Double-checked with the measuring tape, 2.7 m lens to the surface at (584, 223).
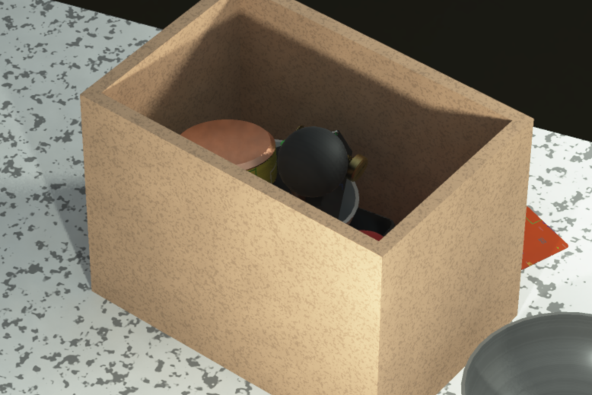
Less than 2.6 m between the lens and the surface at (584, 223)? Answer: no
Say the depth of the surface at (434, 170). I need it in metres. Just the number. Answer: 2.5
